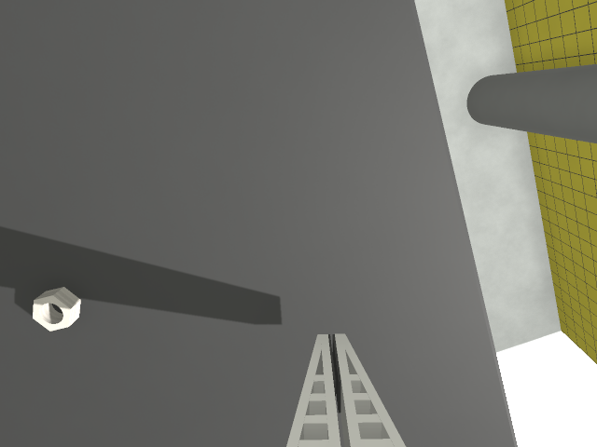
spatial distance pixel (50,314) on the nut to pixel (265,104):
0.134 meters
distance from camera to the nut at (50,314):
0.18 meters
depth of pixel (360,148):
0.157 meters
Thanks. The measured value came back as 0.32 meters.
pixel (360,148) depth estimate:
0.32 meters
